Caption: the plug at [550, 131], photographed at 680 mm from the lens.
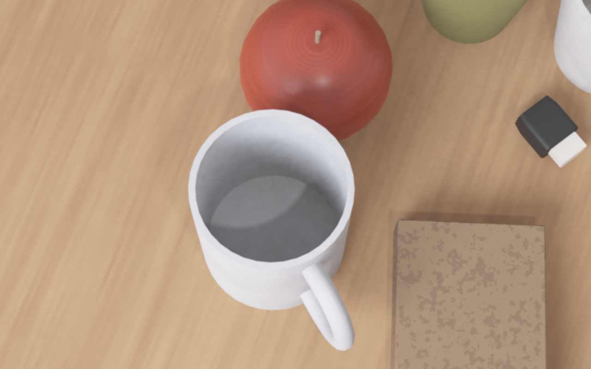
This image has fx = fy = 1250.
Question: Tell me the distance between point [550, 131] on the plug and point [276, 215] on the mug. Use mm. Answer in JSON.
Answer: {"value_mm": 156}

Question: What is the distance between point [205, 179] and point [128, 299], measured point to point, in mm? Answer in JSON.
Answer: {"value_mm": 97}

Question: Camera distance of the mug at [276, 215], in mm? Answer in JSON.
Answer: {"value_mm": 680}

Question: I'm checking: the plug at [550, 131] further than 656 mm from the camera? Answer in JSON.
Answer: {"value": true}

